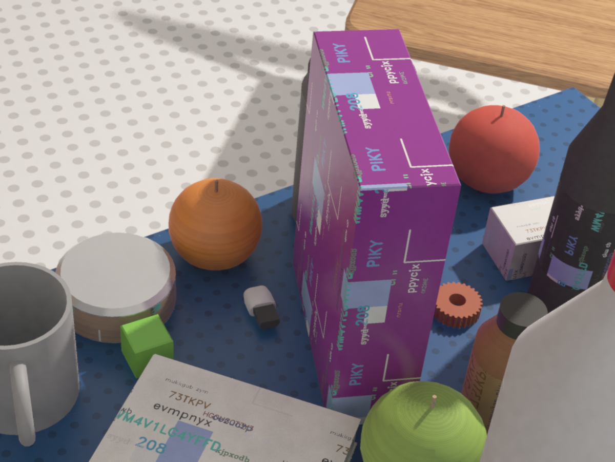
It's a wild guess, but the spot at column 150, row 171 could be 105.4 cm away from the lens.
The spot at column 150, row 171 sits 220.7 cm from the camera.
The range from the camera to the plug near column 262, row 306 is 84.6 cm.
